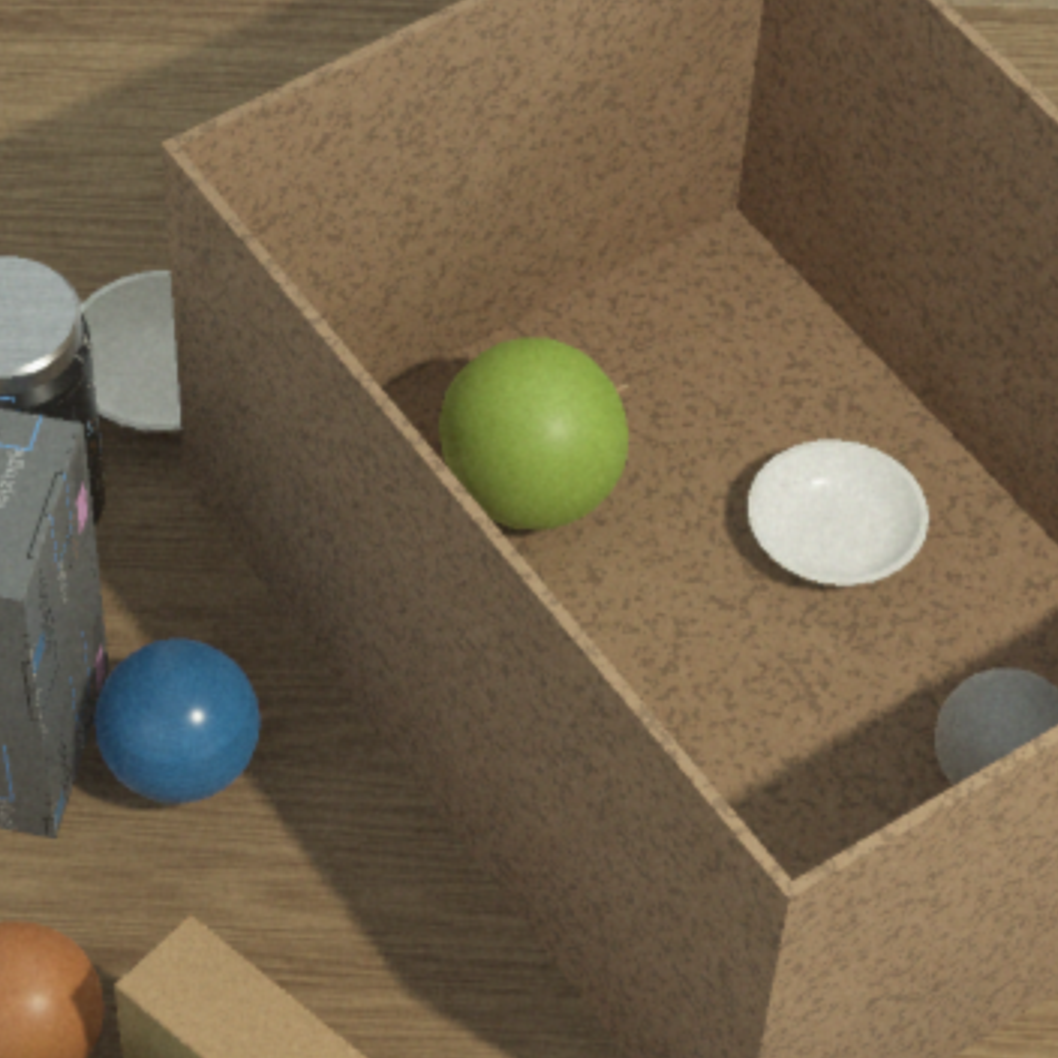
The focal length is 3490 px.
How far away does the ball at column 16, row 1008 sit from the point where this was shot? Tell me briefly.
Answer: 1.3 m from the camera.
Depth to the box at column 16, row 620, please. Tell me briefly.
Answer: The depth is 1.3 m.
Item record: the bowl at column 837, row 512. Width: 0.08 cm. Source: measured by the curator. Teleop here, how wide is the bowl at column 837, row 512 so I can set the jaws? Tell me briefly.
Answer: That 0.08 cm doesn't fit this picture. I'd estimate 0.08 m.
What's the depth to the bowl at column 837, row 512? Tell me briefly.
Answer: About 1.5 m from the camera.
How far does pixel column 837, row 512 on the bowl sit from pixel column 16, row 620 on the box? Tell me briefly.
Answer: Approximately 0.4 m.
